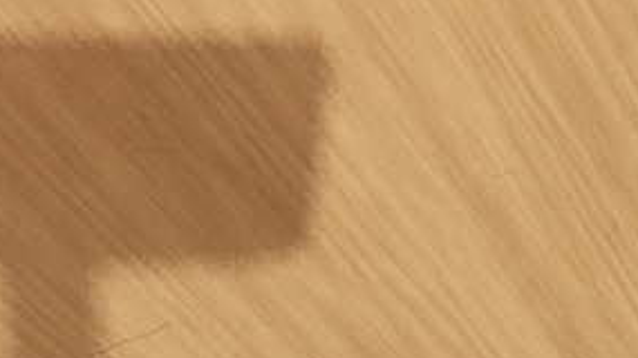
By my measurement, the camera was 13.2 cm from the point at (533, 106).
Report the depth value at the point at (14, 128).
13.3 cm
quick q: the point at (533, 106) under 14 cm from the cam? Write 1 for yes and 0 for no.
1
